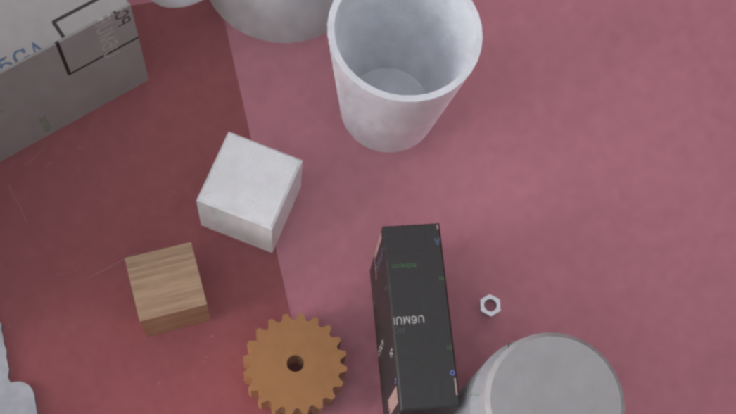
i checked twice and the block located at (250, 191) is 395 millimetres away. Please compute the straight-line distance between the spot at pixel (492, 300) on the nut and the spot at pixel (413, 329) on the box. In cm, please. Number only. 6.8
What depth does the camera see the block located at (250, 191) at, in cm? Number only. 39.5
